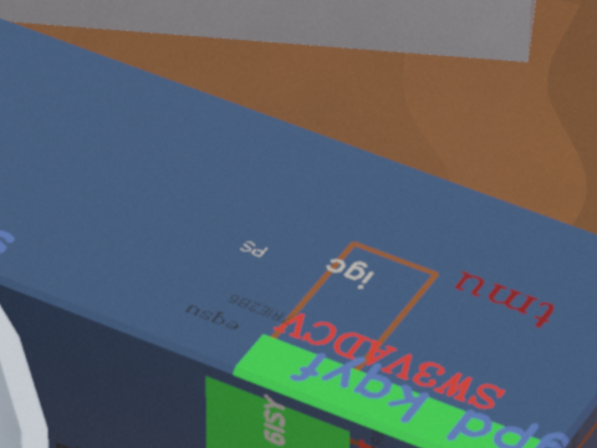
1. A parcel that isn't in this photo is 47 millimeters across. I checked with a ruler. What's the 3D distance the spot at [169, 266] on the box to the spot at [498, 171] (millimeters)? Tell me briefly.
Looks like 88 millimeters.
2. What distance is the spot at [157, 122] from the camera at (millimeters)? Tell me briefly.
About 667 millimeters.
